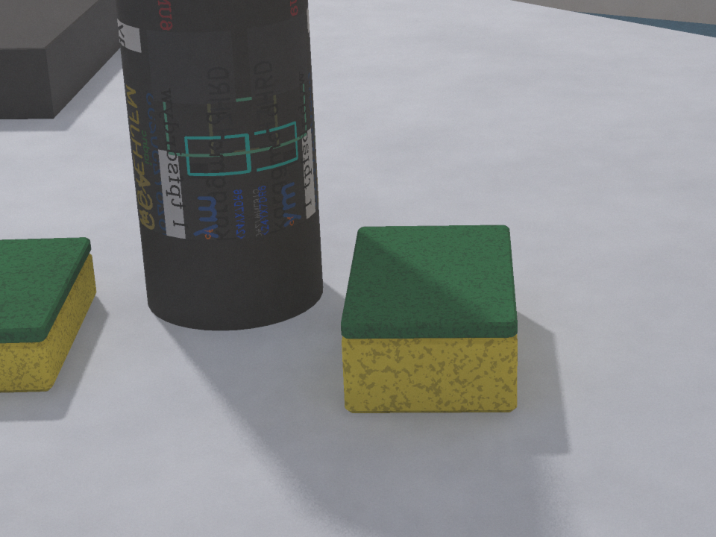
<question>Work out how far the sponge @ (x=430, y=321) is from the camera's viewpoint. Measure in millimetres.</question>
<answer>501 mm</answer>
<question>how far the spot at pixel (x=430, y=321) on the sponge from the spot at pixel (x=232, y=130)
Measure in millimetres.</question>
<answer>116 mm</answer>
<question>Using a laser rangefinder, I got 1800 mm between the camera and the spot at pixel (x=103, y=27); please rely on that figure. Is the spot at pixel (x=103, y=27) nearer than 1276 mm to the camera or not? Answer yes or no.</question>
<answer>no</answer>
